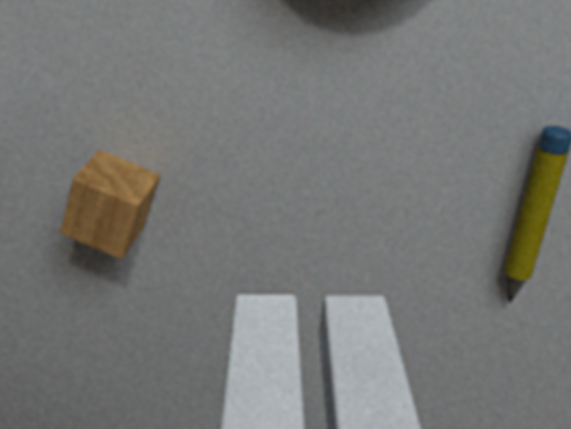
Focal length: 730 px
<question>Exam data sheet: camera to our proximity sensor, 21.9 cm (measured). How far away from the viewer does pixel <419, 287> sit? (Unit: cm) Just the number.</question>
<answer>39.7</answer>
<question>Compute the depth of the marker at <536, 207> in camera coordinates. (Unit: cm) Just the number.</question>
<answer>34.9</answer>
